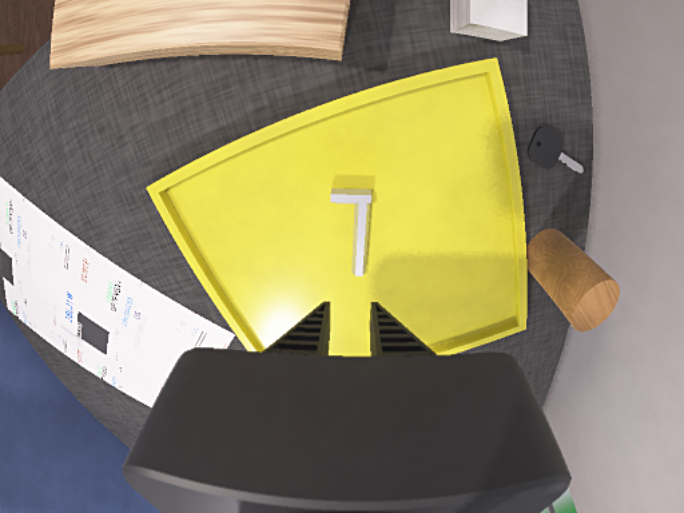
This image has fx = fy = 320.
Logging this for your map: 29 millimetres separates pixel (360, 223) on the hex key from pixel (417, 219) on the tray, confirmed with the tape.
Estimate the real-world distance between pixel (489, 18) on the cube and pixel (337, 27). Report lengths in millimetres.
Roughly 59 millimetres.
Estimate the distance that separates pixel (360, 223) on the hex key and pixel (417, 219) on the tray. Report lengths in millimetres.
29 millimetres.
